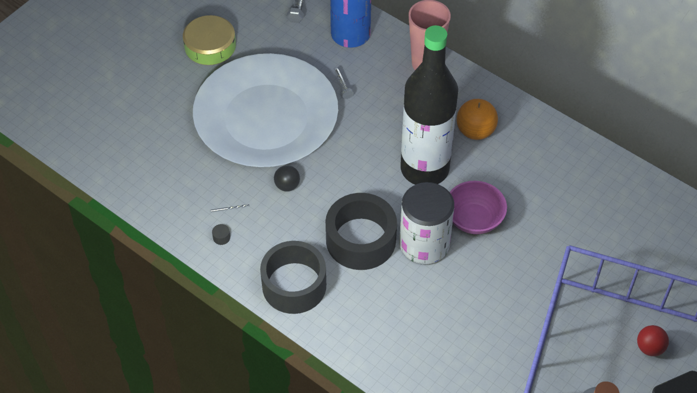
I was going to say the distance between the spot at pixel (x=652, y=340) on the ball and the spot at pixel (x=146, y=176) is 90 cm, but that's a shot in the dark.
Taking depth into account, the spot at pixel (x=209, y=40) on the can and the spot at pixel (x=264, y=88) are 12 cm apart.
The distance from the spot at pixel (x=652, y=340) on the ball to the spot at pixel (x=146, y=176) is 79 cm.
